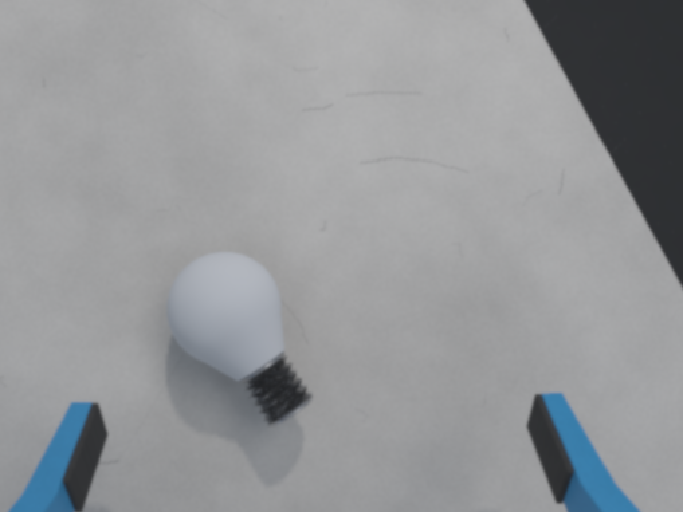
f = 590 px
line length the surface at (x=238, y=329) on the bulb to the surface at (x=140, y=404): 4 cm
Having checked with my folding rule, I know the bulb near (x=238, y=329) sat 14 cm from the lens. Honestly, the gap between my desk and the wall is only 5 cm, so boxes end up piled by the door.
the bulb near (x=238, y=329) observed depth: 14 cm
